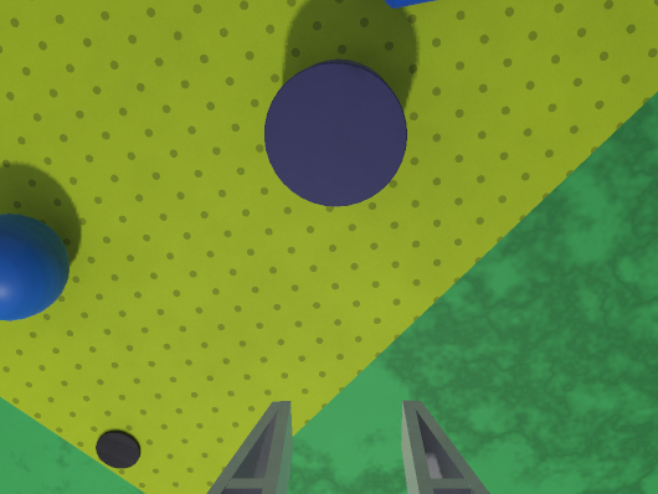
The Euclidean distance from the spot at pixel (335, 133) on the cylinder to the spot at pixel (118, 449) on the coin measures 18cm.
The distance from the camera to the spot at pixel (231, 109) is 21cm.
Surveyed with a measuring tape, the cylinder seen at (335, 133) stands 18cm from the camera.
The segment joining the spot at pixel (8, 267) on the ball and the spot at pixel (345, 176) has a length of 12cm.
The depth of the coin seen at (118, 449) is 27cm.
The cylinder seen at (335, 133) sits 18cm from the camera.
